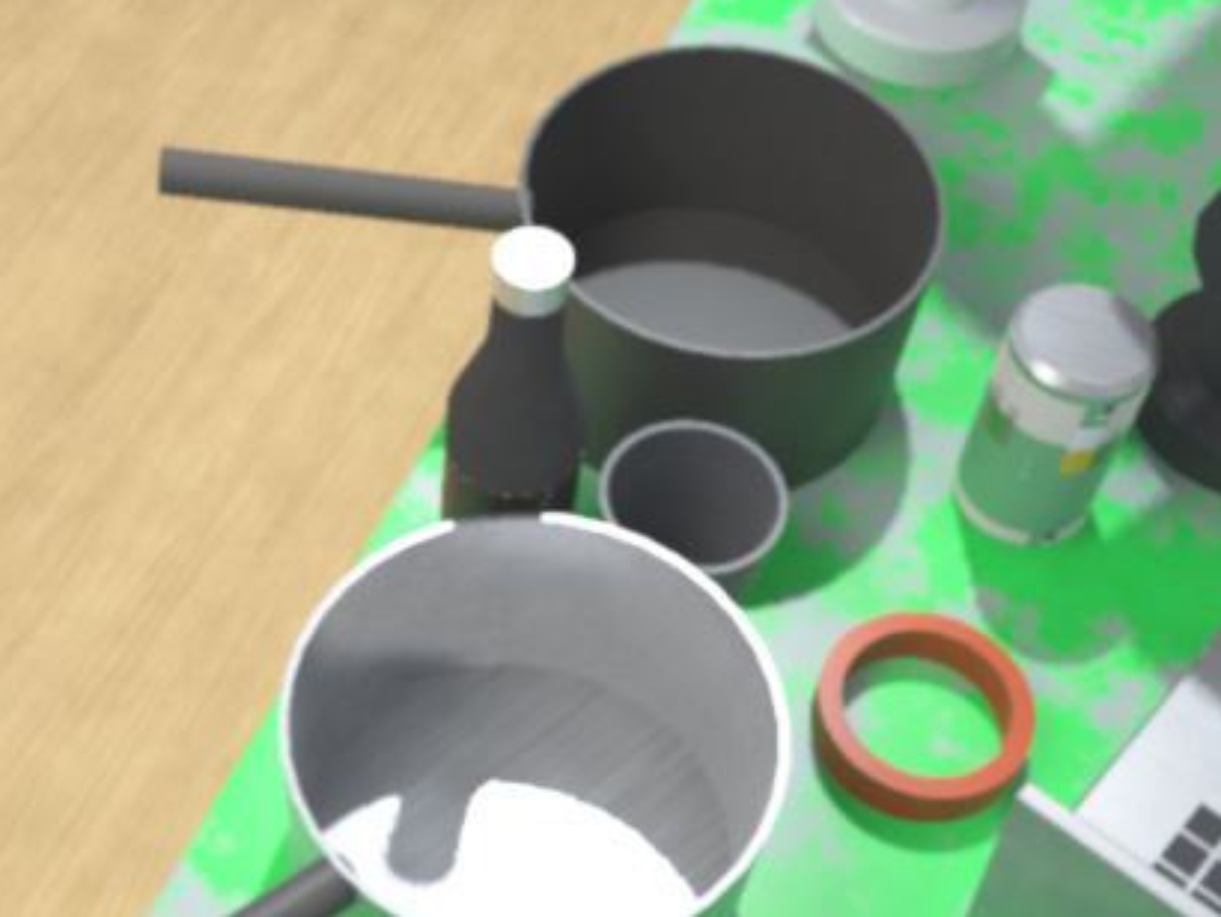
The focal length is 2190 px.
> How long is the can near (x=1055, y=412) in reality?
approximately 0.129 meters
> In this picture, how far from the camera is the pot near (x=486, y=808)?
approximately 0.964 meters
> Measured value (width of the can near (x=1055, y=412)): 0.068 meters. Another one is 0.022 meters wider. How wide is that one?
0.09 meters
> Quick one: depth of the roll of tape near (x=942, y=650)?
approximately 1.107 meters
